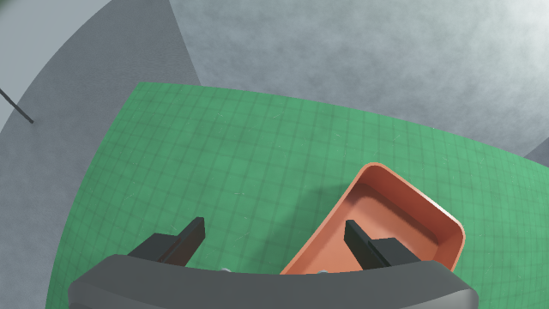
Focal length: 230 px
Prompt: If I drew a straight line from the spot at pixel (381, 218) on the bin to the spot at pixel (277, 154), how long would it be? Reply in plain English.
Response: Estimated: 181 millimetres.

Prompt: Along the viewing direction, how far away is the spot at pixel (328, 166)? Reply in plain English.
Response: It's roughly 337 millimetres from the lens.

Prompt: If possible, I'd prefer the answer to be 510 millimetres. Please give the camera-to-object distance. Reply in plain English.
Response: Its depth is about 337 millimetres.

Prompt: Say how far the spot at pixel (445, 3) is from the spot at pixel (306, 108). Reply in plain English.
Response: Close to 393 millimetres.

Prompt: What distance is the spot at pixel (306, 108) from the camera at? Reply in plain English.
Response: Its depth is about 392 millimetres.

